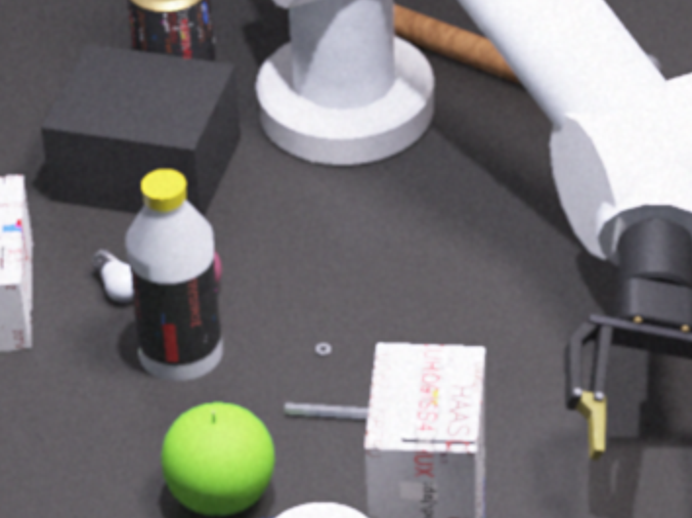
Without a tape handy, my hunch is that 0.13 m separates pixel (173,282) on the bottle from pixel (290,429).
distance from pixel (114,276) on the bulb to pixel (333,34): 0.26 m
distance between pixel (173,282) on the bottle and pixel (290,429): 0.14 m
